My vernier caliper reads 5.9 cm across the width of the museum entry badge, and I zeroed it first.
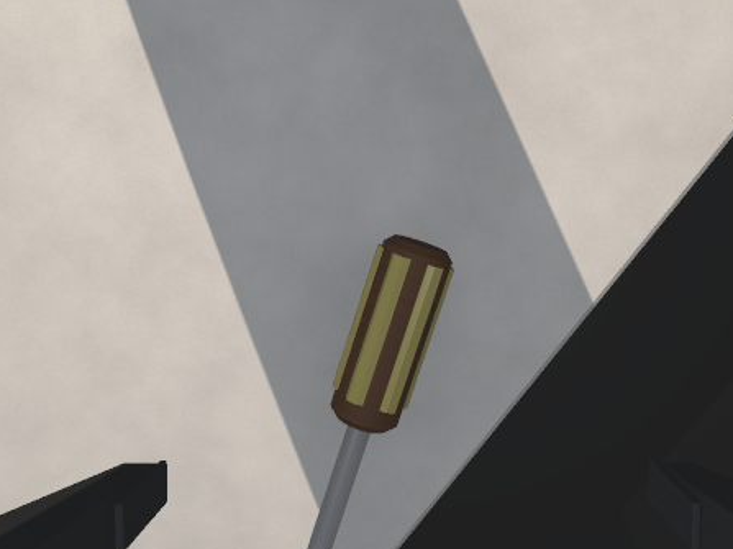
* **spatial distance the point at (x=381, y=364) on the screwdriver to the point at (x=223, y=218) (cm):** 8.4
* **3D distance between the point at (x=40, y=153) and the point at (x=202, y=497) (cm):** 14.7
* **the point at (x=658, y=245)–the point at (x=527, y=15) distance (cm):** 96.2
